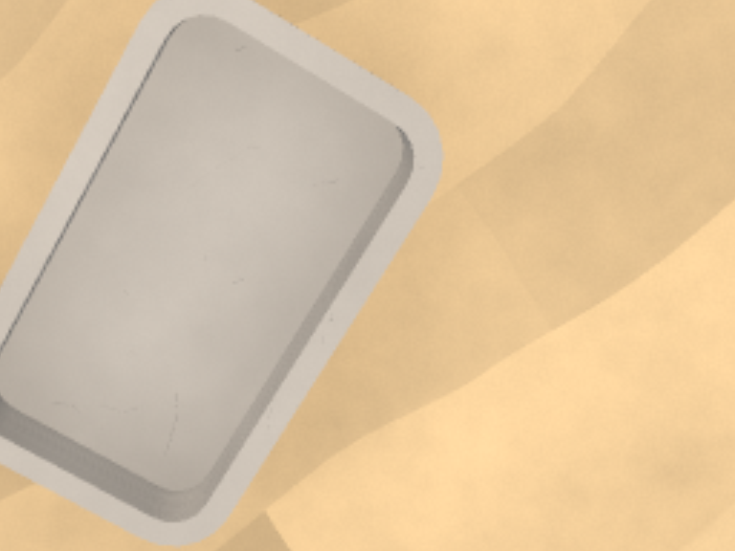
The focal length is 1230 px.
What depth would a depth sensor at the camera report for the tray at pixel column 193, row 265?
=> roughly 0.372 meters
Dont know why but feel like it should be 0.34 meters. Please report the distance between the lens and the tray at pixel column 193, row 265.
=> roughly 0.372 meters
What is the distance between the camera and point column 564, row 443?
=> roughly 0.399 meters
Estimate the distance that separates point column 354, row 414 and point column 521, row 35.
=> roughly 0.122 meters
